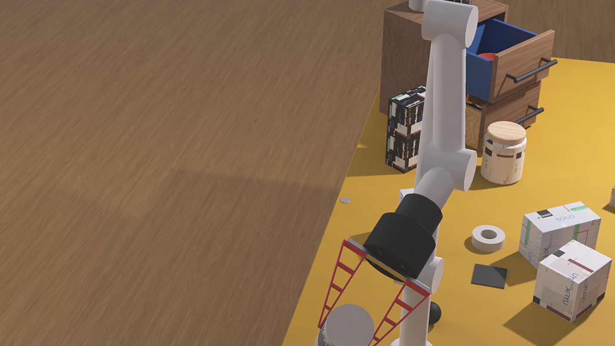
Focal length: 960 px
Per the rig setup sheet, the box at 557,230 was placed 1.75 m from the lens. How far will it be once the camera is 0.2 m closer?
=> That would be 1.55 m.
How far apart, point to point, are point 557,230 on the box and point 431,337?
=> It comes to 0.33 m.
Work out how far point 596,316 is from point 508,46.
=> Straight line: 0.77 m.
